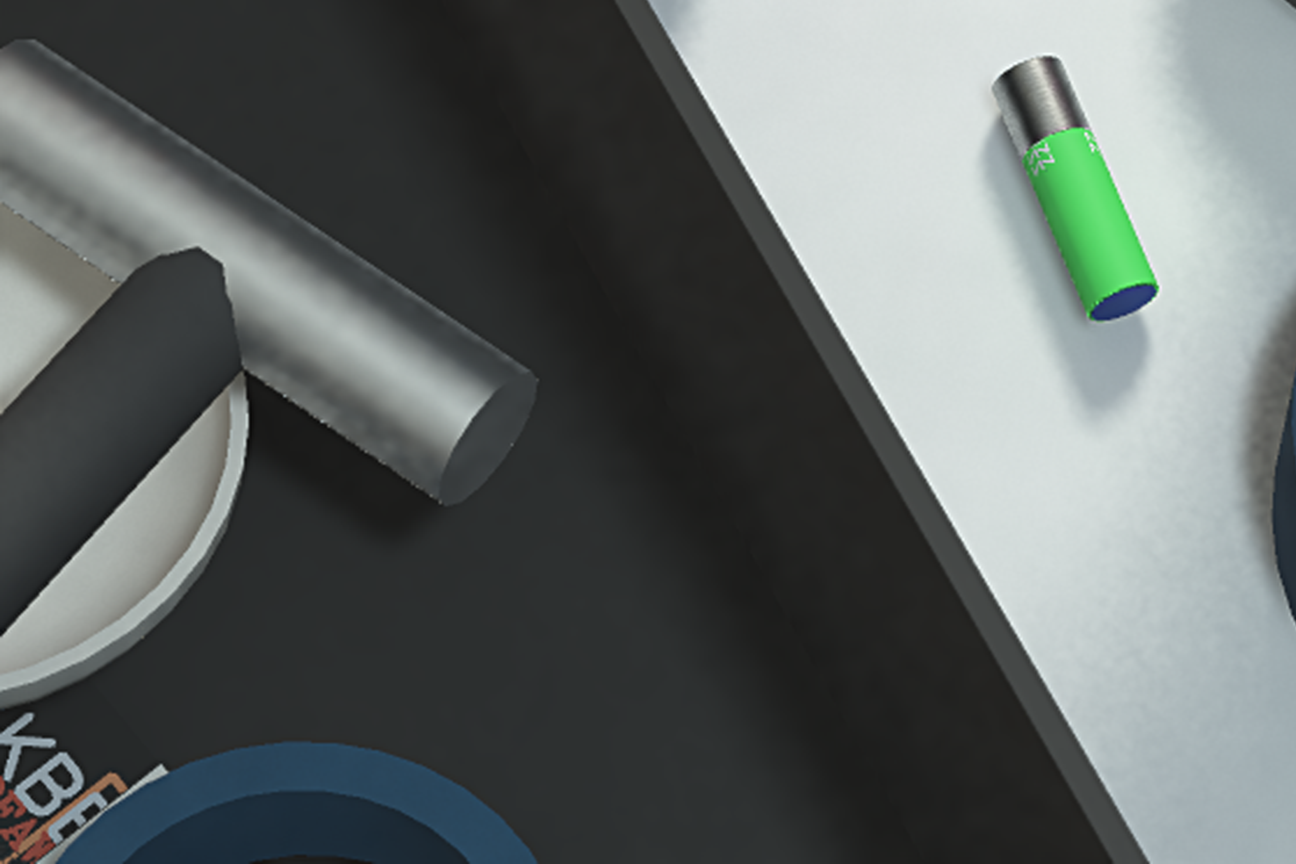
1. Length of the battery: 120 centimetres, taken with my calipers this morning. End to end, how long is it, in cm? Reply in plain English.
It looks closer to 5.2 centimetres, so I'd double-check that 120 centimetres.
